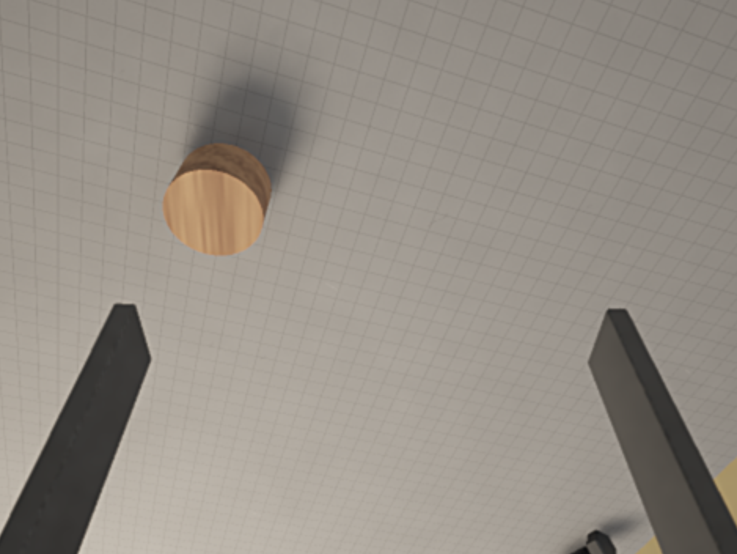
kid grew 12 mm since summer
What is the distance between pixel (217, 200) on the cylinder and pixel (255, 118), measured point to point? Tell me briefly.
Pixel (217, 200) on the cylinder and pixel (255, 118) are 34 mm apart.
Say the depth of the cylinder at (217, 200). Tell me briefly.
Measured from the camera, the cylinder at (217, 200) is 218 mm away.
